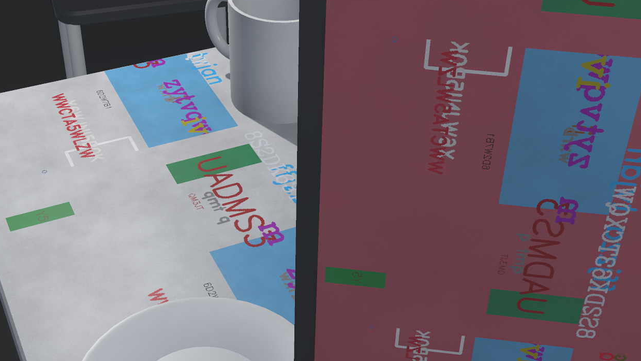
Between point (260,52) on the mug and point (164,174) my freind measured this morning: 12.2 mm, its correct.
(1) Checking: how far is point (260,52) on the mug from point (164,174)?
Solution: I think there's been a mix-up: it looks like 12.2 centimetres, not 12.2 mm.
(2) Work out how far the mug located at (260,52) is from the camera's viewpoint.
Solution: Around 78.2 centimetres.
